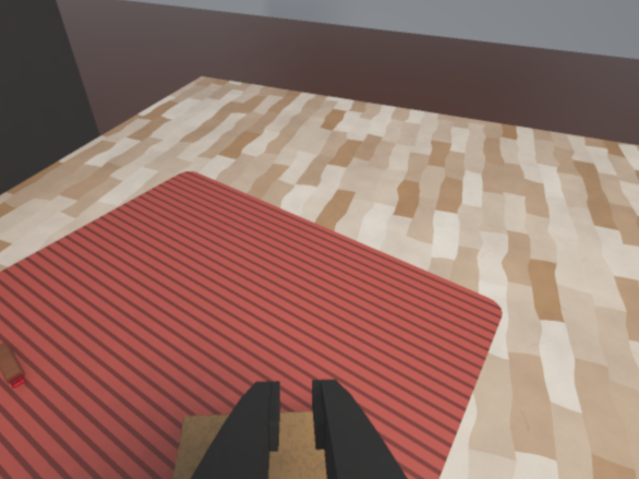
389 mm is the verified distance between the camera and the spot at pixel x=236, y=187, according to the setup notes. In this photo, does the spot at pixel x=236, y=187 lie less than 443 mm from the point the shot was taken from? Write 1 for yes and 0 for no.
1

